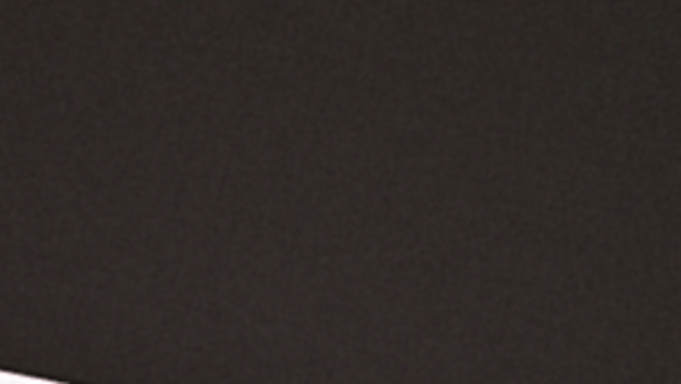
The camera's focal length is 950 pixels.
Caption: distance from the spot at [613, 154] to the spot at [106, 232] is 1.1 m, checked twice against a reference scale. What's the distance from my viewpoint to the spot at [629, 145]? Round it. 2.1 m
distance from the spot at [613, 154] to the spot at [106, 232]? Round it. 1.1 m
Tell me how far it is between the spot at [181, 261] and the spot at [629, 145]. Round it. 1 m
